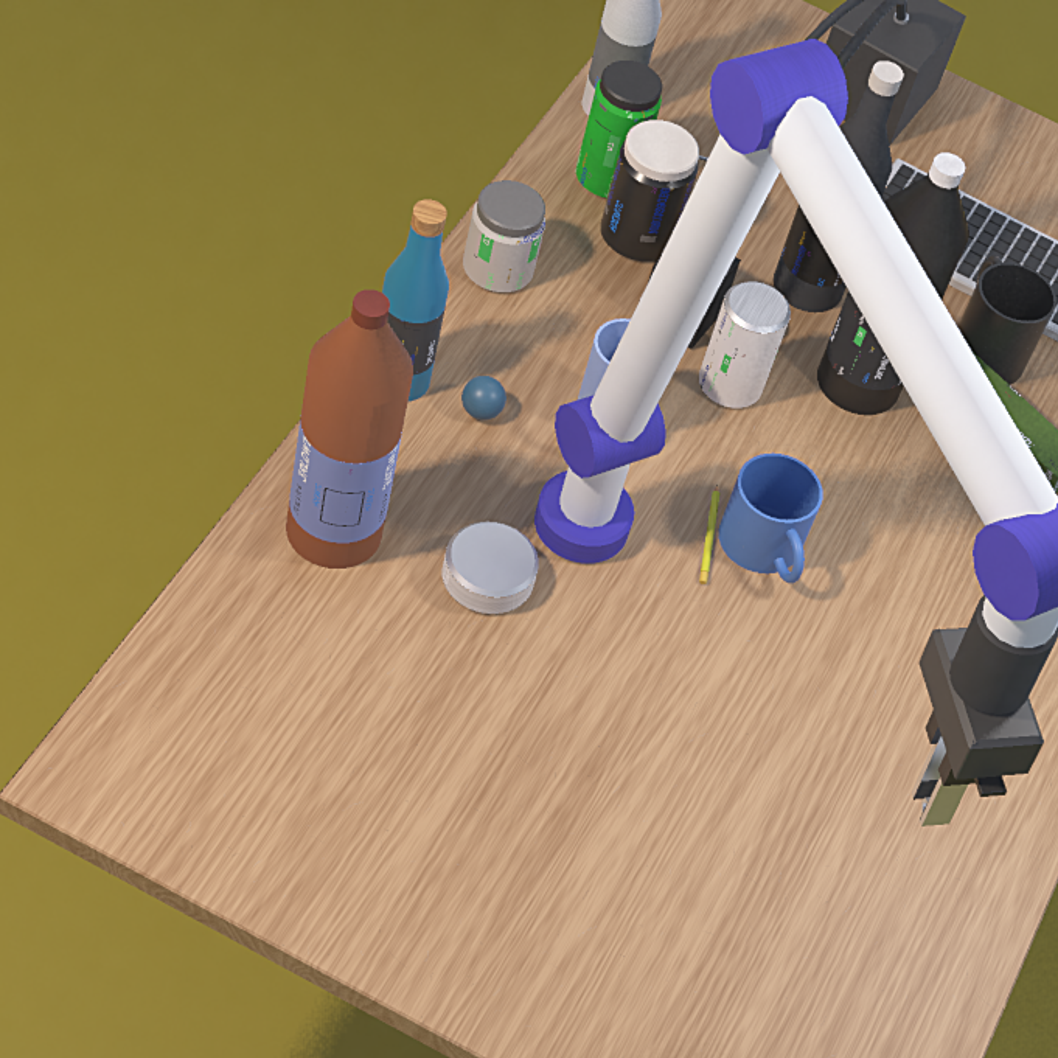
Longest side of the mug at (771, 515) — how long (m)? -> around 0.11 m
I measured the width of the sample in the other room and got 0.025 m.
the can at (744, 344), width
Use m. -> around 0.06 m
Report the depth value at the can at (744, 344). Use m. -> around 2.3 m
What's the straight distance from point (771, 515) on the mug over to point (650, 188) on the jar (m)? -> around 0.36 m
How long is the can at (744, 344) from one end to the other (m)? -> around 0.13 m
